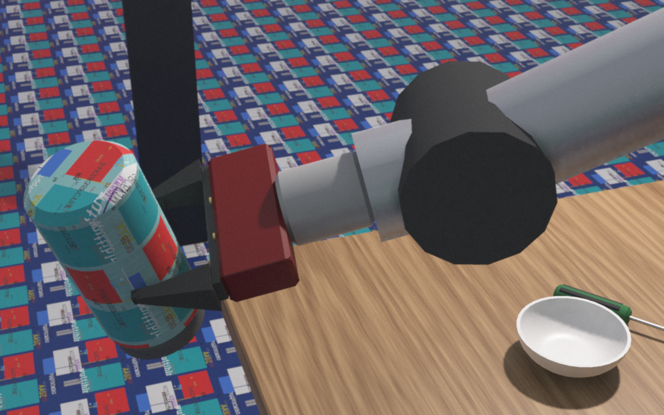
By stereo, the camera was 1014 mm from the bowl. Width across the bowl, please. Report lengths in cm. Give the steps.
Distance ~ 101.4 cm, as given
Edges: (517, 323), (627, 350)
Apparent span = sqrt((627 - 517)**2 + (350 - 323)**2) = 113 px
Focal length ~ 970 px
Real span = distance * apparent span / focal length = 101.4 * 113 / 970 = 11.8 cm
